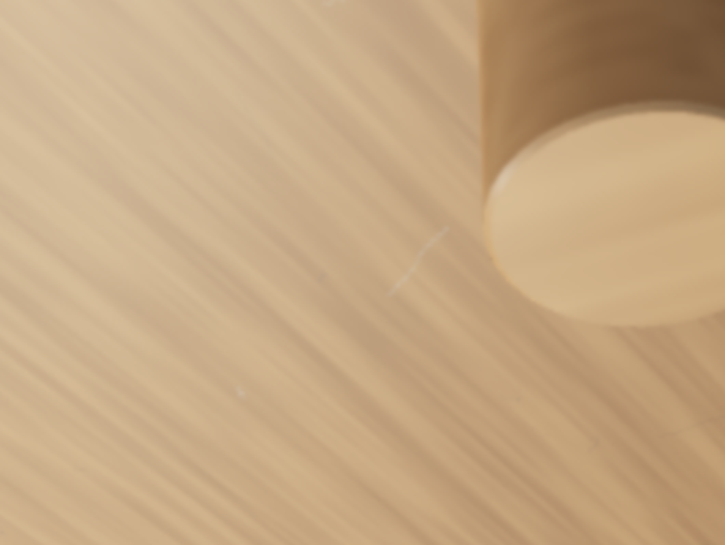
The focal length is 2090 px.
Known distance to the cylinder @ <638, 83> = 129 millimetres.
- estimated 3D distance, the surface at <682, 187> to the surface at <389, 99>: 38 millimetres
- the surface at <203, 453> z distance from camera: 201 millimetres
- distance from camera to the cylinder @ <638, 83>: 129 millimetres
